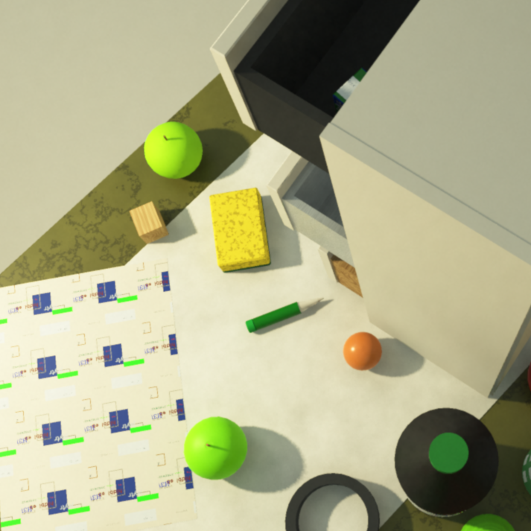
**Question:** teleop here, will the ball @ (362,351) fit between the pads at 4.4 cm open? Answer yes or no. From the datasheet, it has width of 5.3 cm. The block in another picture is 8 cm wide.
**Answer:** no

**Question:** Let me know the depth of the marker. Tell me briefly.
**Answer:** The depth is 137.9 cm.

